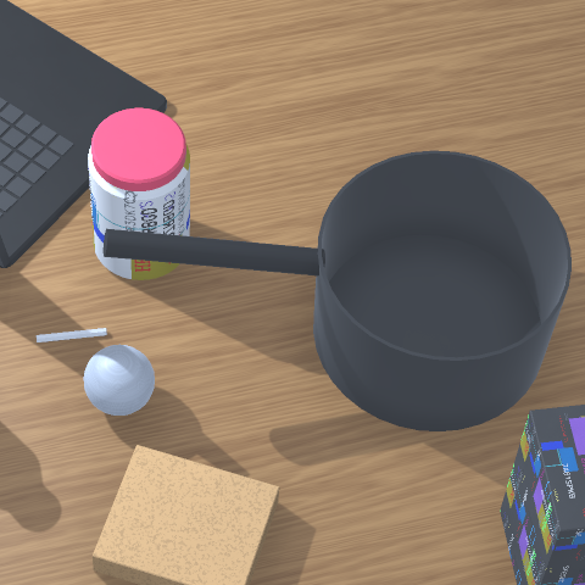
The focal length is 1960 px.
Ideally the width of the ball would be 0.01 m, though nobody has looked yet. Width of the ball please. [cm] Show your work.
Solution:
Distance from the camera ~ 154.6 cm
Edges: (84, 380), (154, 380)
Span in the image = 154 - 84 = 70 px
True span = distance from the camera * span in the image / focal length = 154.6 * 70 / 1960 = 5.5 cm
